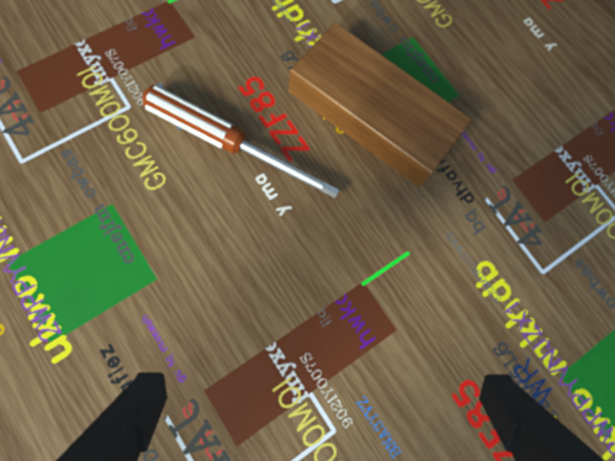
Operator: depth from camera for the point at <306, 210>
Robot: Seen from the camera, the point at <306, 210> lies at a depth of 10 inches.
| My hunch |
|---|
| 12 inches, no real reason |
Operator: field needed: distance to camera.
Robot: The point at <306, 210> is at a depth of 10 inches.
